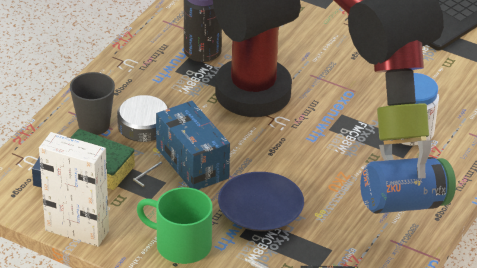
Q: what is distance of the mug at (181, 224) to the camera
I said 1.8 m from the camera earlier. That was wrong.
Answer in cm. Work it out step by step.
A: Actual size: about 8.9 cm
Opposite edges: (156, 235), (212, 215)
Apparent size = sqrt((212 - 156)^2 + (235 - 215)^2) = 59 px
Focal length: about 1670 px
Depth = focal length * actual size / apparent size = 1670 * 8.9 / 59 = 251.9 cm
